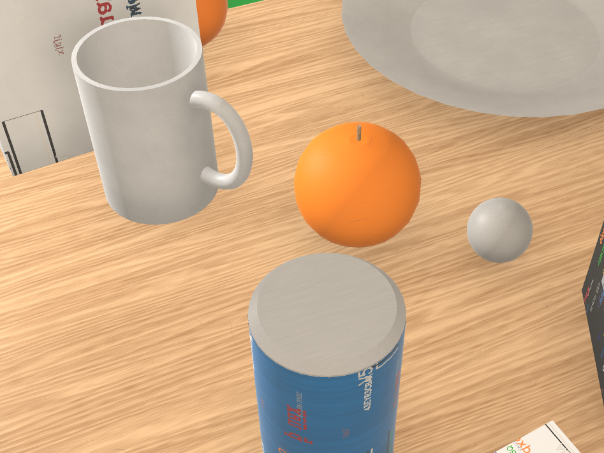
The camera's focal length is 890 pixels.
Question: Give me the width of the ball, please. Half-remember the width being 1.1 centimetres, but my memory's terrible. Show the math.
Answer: Distance from the camera ~ 53.0 cm
Endpoints: (470, 244), (529, 215)
Apparent size = sqrt((529 - 470)**2 + (244 - 215)**2) = 66 px
Actual size = distance from the camera * apparent size / focal length = 53.0 * 66 / 890 = 3.9 cm
